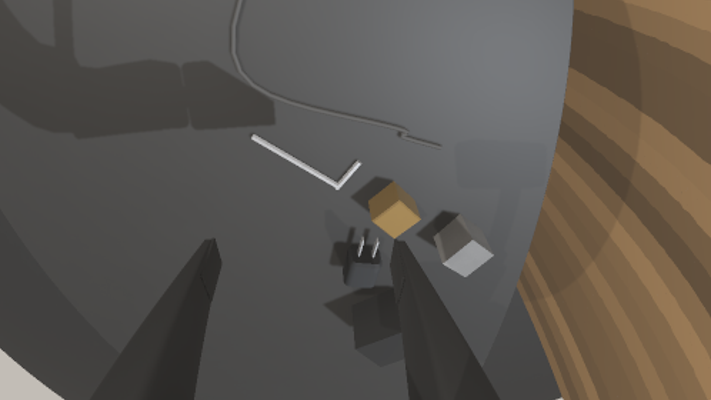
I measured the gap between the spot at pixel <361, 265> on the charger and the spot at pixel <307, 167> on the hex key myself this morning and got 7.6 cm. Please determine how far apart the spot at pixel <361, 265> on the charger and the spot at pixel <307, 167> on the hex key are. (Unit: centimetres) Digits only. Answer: 7.6
